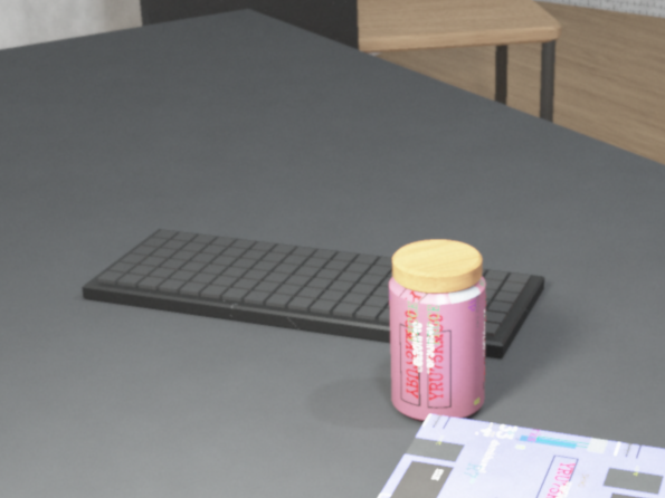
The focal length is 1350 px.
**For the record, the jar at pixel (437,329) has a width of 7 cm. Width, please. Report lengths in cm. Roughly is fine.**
7 cm

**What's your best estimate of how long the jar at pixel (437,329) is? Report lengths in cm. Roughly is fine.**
13 cm

